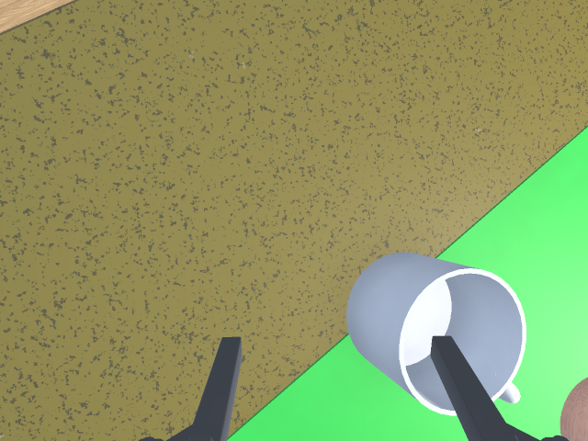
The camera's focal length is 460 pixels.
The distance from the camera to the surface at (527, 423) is 38.7 cm.
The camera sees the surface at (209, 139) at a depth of 30 cm.
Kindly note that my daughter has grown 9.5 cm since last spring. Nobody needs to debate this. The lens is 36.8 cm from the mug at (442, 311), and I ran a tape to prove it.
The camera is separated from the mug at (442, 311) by 36.8 cm.
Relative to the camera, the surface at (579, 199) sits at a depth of 40.6 cm.
